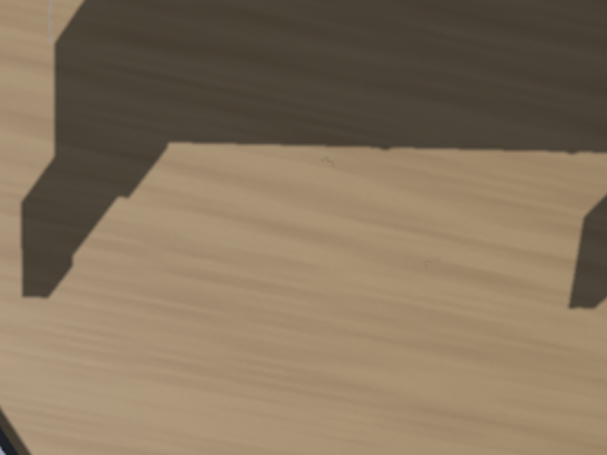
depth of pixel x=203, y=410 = 20.8 cm
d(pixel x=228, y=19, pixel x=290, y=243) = 4.5 cm
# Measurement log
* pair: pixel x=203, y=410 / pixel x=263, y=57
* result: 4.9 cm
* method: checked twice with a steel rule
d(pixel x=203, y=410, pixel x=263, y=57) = 4.9 cm
